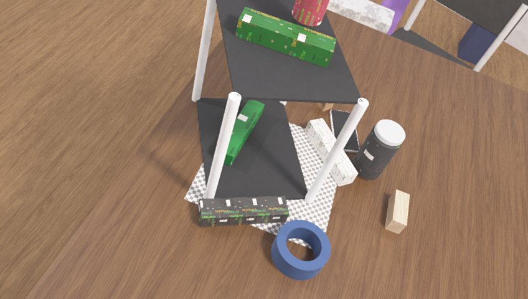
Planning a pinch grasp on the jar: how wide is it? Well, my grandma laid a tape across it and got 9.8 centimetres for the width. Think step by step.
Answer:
Actual size = 9.8 cm, as given
No estimate is needed, so the answer is 9.8 cm.
